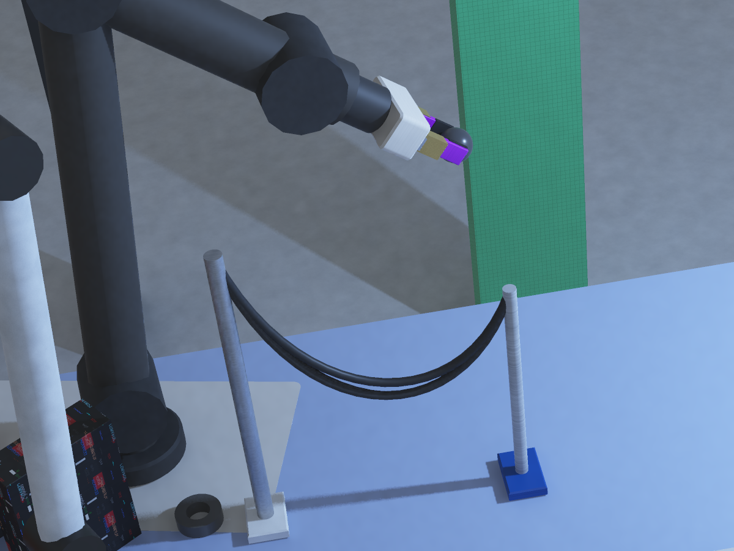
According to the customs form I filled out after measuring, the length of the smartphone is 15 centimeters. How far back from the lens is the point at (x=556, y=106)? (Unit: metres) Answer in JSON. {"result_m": 3.27}
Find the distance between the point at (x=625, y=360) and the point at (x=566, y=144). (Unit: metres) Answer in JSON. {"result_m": 1.09}
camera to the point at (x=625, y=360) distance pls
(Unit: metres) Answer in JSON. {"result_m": 2.31}
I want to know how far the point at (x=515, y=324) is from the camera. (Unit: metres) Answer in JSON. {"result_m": 1.98}
